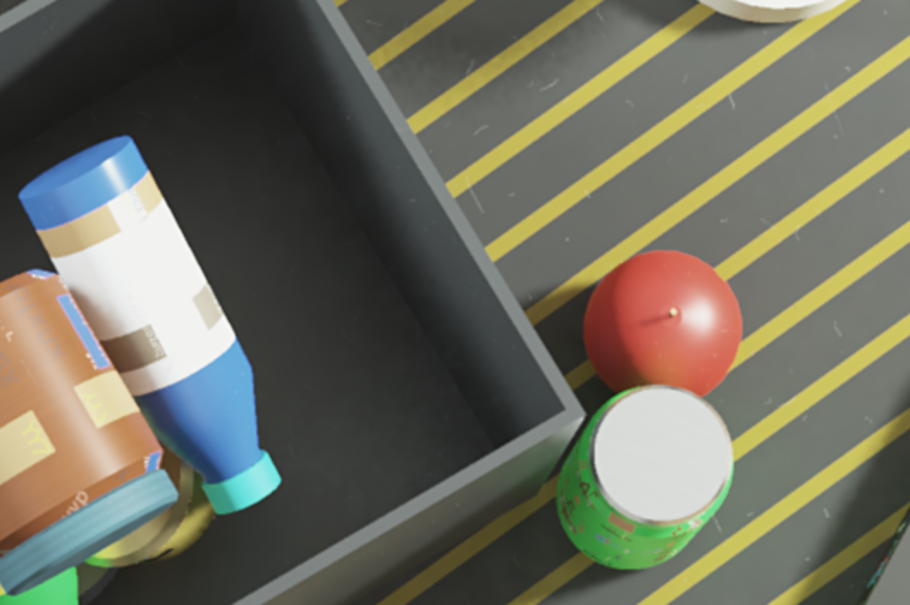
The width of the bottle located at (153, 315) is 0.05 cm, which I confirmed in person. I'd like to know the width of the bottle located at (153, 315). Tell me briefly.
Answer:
0.05 cm can't be right. It looks like about 0.05 m.
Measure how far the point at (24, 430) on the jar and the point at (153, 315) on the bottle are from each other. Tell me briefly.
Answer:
It's about 0.08 m.
